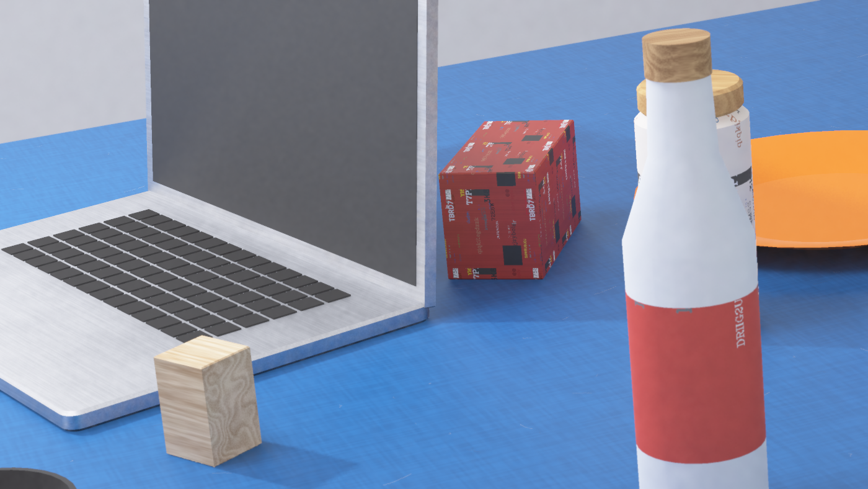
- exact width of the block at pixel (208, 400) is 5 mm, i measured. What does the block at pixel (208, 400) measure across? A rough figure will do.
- I think there's been a mix-up: it looks like 5 cm, not 5 mm.
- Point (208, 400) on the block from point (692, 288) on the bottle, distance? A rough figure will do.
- 29 cm
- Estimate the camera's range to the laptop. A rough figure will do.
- 157 cm
